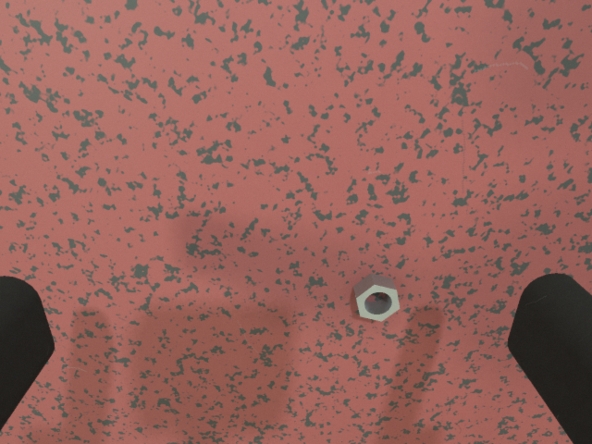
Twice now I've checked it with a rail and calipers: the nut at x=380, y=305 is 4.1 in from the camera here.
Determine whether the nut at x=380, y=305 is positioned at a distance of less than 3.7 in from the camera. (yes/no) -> no
